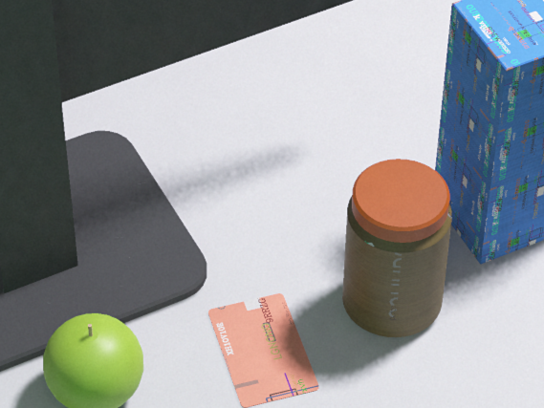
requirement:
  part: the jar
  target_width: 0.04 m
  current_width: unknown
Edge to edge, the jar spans 0.07 m.
